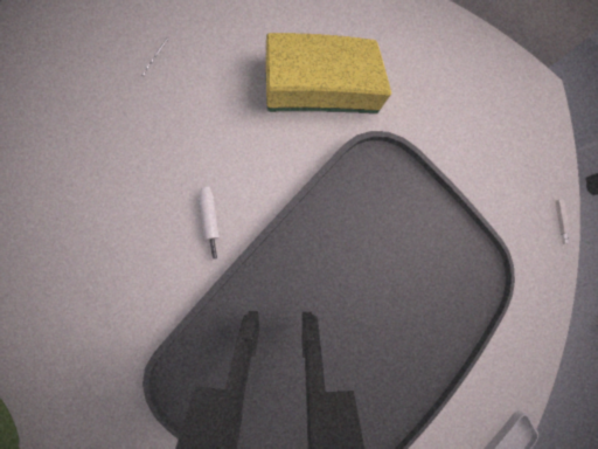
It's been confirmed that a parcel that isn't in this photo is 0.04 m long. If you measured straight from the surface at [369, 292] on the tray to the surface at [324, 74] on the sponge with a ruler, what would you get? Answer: Around 0.163 m, point to point.
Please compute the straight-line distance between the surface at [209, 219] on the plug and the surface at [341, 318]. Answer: approx 0.114 m
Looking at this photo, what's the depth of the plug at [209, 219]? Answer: The depth is 0.188 m.
